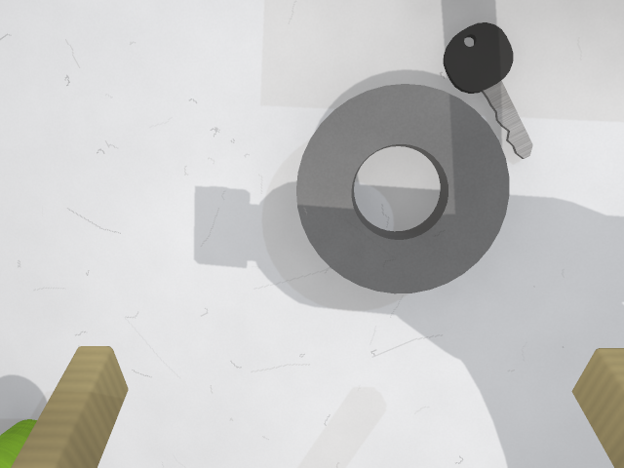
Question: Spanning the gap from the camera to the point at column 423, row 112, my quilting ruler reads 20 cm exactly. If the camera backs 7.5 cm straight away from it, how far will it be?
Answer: 27.5 cm

